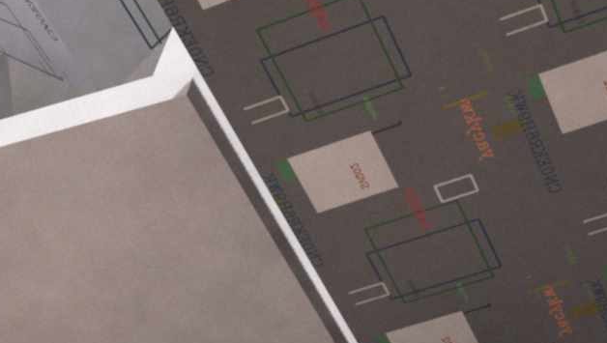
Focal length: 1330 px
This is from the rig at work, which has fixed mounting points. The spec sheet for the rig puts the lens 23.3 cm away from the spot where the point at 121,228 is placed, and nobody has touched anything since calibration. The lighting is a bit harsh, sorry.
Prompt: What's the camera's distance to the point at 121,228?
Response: That's 23.3 cm.

